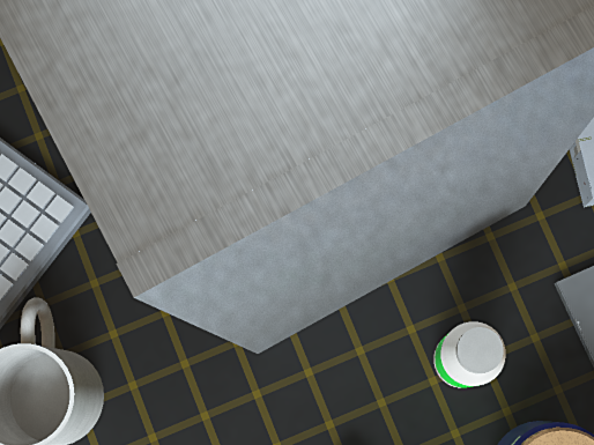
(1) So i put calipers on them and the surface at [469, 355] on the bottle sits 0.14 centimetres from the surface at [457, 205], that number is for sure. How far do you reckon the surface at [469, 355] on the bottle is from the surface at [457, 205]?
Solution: That 0.14 centimetres doesn't fit this picture. I'd estimate 11.2 centimetres.
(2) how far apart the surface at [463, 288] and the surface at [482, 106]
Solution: 43.4 centimetres
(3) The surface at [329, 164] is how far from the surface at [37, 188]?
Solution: 49.1 centimetres
